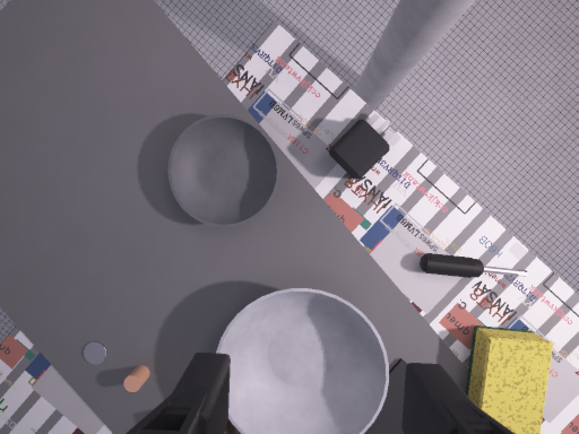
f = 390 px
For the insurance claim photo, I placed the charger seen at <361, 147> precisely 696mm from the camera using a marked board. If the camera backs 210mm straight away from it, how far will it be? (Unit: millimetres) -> 906mm
